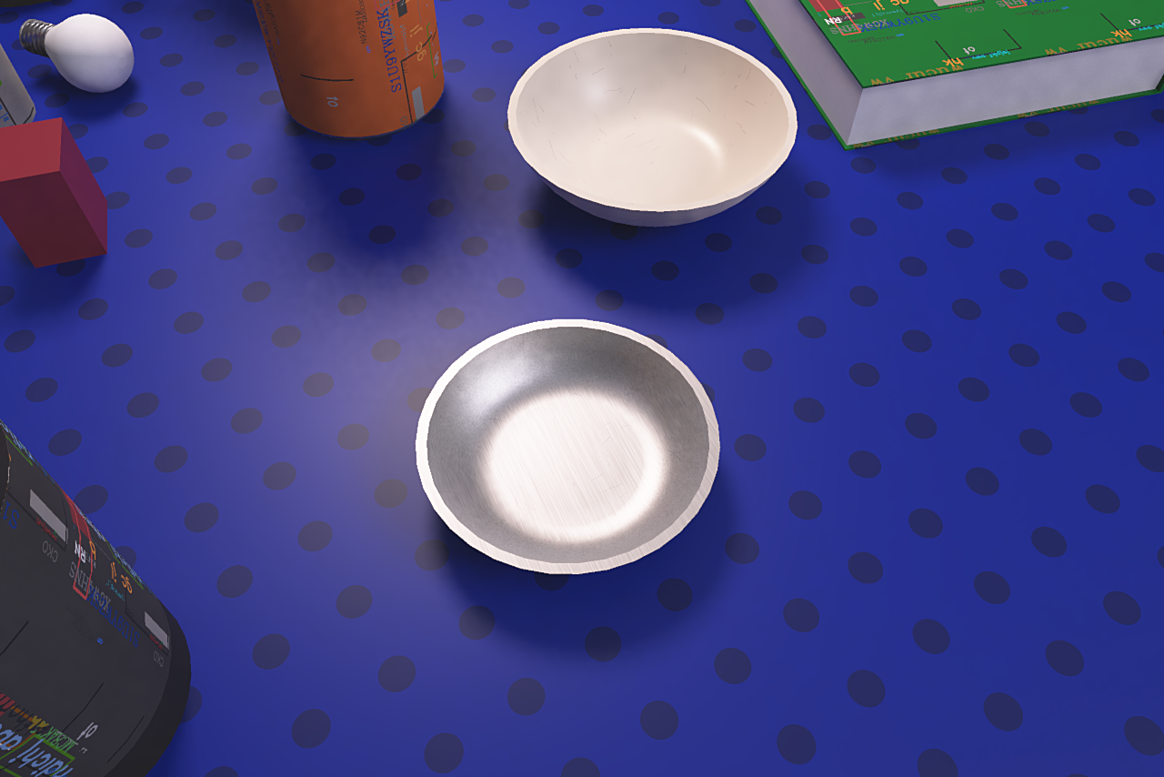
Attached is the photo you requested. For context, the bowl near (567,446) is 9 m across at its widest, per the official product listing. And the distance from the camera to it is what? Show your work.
9 m can't be right, so I'll go by the picture.
Physical size ≈ 8.6 cm
Edges: (416, 446), (719, 446)
Size in pixels = 719 - 416 = 303 px
Focal length ≈ 930 px
Depth = focal length * physical size / size in pixels = 930 * 8.6 / 303 = 26.4 cm
